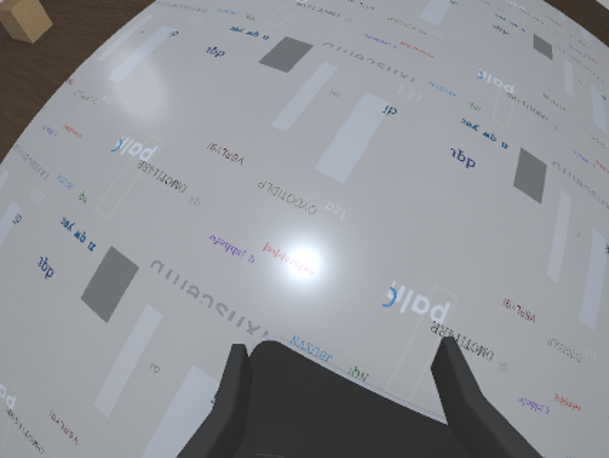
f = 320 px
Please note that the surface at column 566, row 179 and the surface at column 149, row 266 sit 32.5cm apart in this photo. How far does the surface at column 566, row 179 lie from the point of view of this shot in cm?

approx. 20.7cm

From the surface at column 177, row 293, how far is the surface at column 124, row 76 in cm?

approx. 20.8cm

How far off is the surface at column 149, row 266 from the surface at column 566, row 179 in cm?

32.5cm

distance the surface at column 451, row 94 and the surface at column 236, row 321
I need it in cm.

approx. 23.5cm

